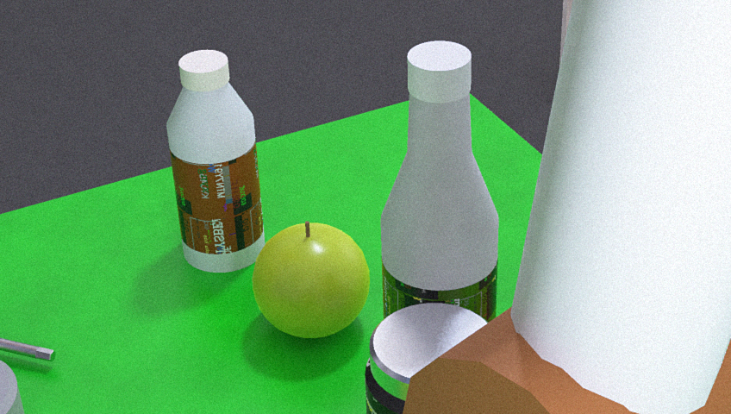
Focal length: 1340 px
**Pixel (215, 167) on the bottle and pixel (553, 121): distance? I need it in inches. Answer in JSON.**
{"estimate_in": 16.7}

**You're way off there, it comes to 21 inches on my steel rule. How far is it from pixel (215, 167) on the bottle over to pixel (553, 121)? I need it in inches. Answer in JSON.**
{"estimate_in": 21}

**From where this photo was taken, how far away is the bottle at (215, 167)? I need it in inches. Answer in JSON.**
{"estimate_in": 41.3}

